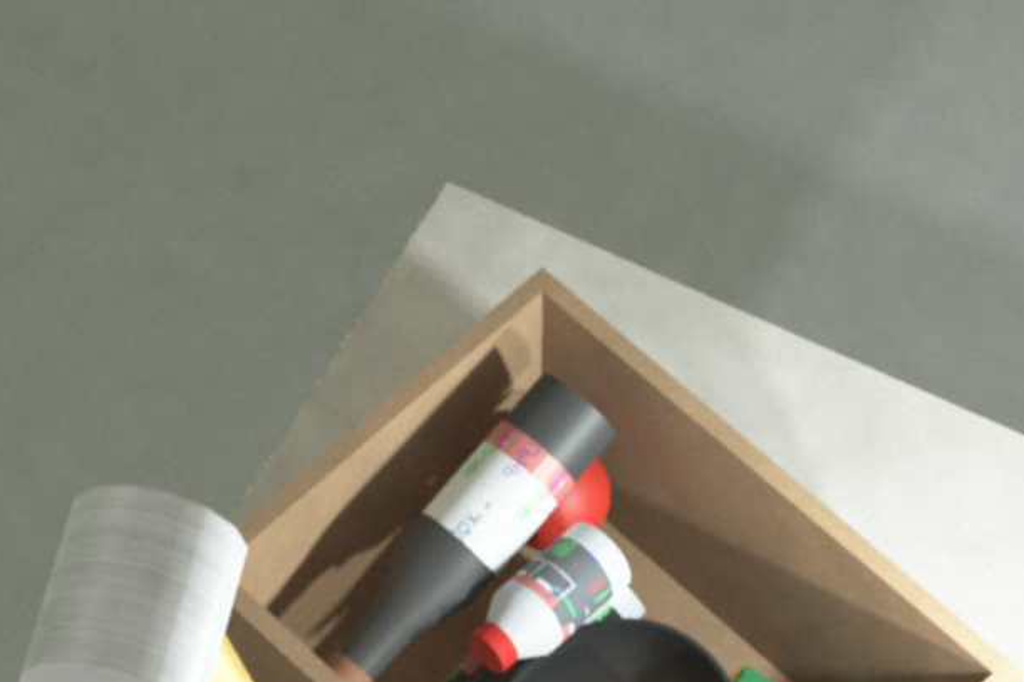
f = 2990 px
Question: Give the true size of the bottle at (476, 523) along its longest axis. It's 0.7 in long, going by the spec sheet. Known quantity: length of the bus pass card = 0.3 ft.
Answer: That 0.7 in doesn't fit this picture. I'd estimate 0.7 ft.

